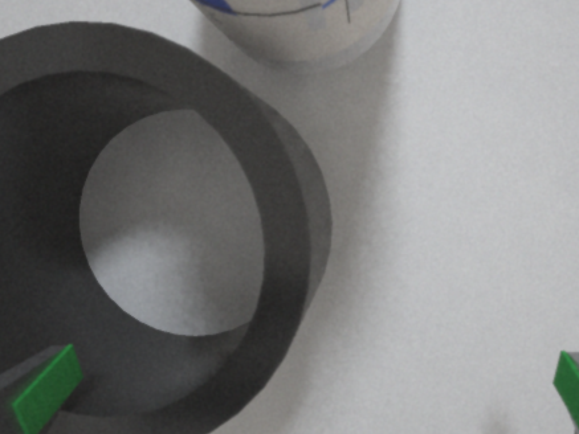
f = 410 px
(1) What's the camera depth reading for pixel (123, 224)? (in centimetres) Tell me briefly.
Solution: Roughly 14.7 cm.
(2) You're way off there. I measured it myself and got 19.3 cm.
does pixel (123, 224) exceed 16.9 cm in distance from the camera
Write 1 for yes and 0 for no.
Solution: 1
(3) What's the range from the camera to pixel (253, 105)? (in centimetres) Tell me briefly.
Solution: 11.2 cm.
